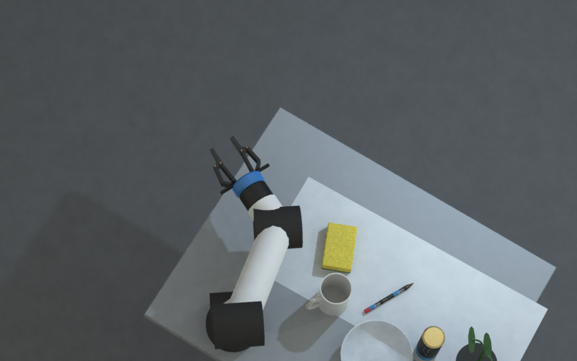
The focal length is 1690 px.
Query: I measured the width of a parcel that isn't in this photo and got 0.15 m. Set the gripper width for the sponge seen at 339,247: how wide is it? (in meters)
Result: roughly 0.07 m
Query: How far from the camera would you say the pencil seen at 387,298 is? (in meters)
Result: roughly 4.05 m
